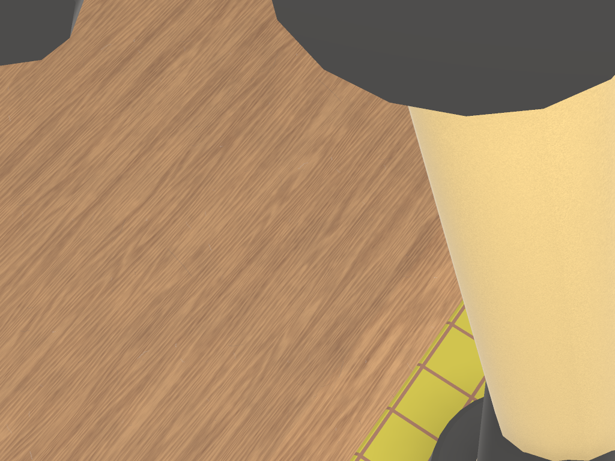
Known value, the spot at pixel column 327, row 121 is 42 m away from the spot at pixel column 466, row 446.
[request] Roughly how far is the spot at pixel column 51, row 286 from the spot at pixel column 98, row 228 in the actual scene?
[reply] 4.3 inches
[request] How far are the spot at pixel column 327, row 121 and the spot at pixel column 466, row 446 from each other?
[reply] That 42 m doesn't fit this picture. I'd estimate 42 inches.
